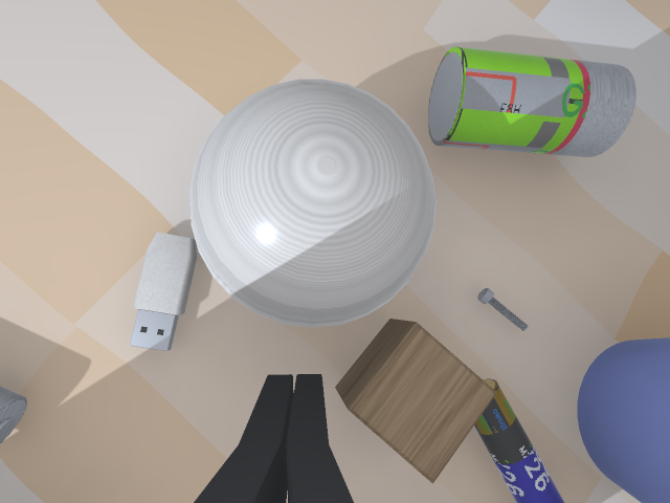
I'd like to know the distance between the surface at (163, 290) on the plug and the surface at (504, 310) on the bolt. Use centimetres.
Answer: approx. 12.1 cm
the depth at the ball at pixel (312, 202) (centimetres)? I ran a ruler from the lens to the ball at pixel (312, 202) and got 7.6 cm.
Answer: 7.6 cm
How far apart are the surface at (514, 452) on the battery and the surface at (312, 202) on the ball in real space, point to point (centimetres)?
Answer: approx. 11.1 cm
